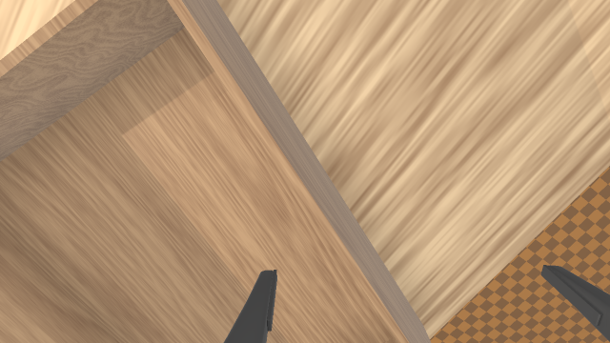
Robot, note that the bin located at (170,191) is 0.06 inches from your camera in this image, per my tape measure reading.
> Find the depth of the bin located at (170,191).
That 0.06 inches doesn't fit this picture. I'd estimate 9.1 inches.
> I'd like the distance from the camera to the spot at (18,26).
Around 8 inches.
